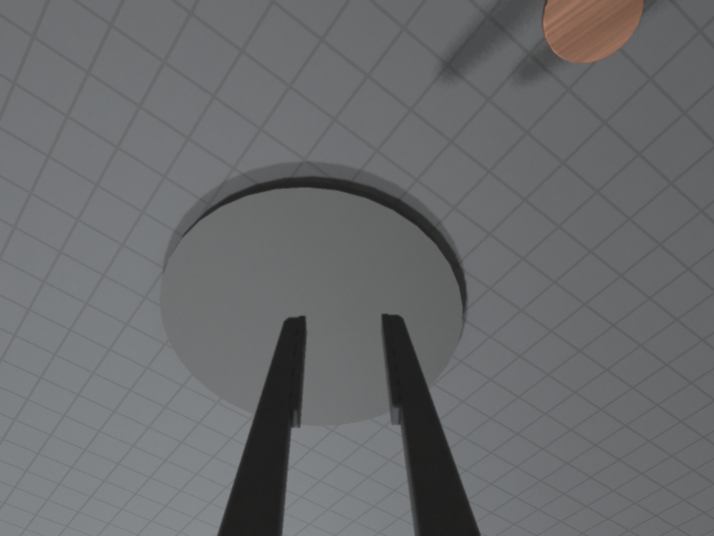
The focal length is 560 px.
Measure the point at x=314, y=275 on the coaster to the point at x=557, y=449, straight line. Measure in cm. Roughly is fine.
about 13 centimetres

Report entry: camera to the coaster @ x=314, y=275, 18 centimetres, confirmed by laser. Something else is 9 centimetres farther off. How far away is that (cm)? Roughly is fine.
27 centimetres

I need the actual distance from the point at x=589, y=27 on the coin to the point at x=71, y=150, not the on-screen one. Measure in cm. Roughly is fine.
about 14 centimetres

